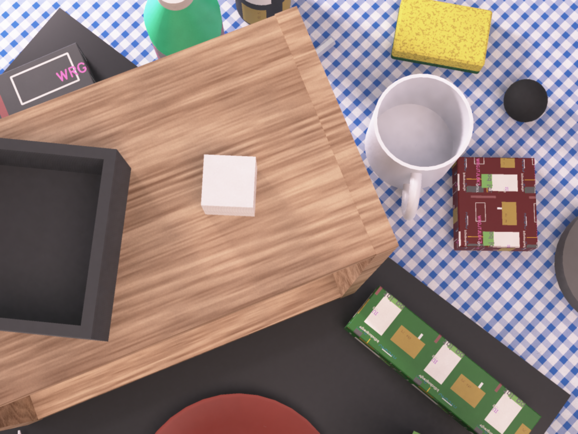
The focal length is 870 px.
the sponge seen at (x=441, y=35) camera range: 32 inches.
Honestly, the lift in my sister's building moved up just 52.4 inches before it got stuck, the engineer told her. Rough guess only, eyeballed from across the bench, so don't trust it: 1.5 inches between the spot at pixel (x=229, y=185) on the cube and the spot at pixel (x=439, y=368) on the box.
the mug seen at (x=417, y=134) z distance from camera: 32.2 inches.
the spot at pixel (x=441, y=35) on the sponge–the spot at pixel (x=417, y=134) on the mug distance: 3.7 inches.
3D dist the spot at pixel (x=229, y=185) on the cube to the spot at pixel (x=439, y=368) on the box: 13.8 inches.
